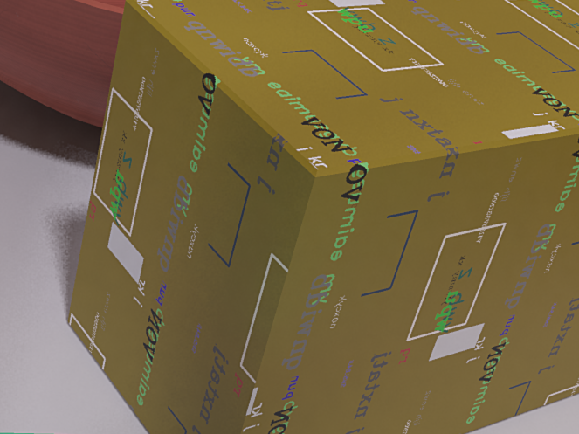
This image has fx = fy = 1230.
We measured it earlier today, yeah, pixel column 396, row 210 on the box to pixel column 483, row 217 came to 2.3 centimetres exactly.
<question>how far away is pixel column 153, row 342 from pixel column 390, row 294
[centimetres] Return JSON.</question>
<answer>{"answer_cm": 4.8}</answer>
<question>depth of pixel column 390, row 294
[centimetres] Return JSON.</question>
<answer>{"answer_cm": 21.4}</answer>
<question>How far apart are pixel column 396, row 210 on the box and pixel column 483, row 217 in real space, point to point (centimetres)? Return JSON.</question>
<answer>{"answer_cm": 2.3}</answer>
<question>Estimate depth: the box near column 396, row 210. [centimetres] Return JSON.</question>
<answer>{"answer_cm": 20.1}</answer>
